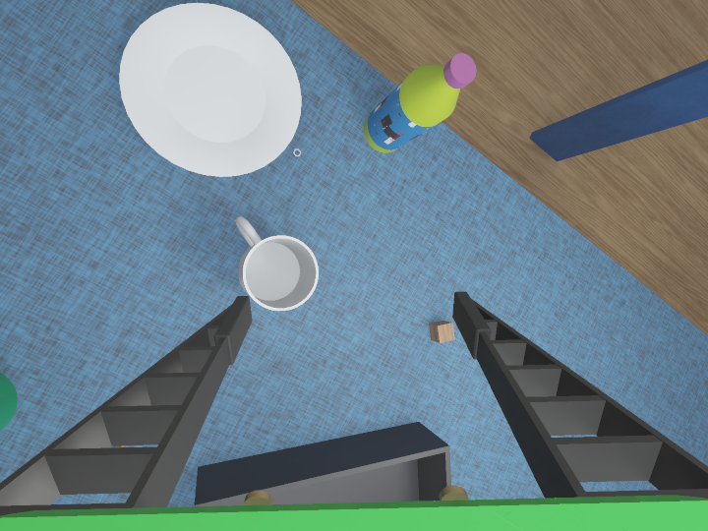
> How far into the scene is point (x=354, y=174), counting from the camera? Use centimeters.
~56.7 centimeters
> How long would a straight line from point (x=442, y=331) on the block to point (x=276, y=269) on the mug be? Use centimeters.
~25.6 centimeters
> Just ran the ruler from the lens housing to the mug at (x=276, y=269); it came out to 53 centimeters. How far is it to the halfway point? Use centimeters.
26.5 centimeters
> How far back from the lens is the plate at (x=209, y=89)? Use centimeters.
~50.1 centimeters
